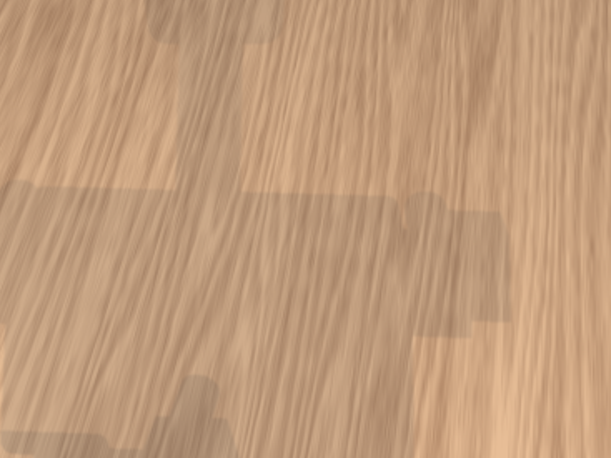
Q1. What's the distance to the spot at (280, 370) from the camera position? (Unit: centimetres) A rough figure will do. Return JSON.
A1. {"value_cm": 33}

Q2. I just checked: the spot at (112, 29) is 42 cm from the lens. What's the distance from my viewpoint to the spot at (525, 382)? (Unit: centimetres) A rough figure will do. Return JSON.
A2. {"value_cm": 33}

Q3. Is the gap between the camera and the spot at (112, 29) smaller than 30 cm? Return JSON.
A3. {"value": false}

